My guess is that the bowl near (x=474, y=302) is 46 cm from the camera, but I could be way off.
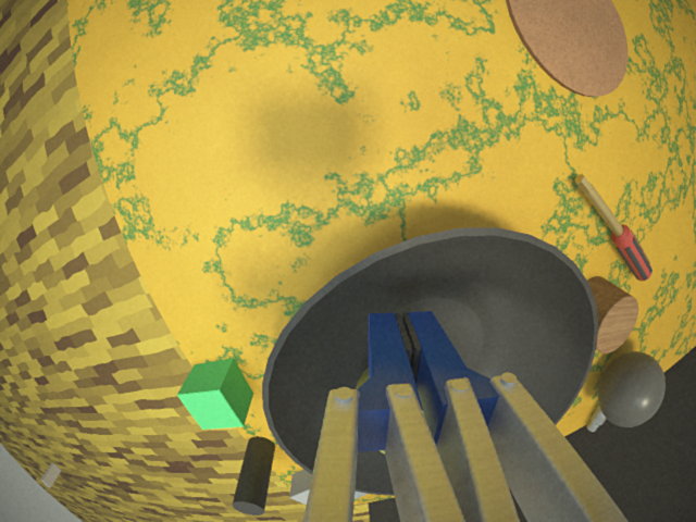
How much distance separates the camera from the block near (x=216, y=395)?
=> I'd say 15.8 cm.
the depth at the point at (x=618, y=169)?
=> Somewhere near 14.9 cm.
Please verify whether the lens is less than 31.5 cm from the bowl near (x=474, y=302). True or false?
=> true
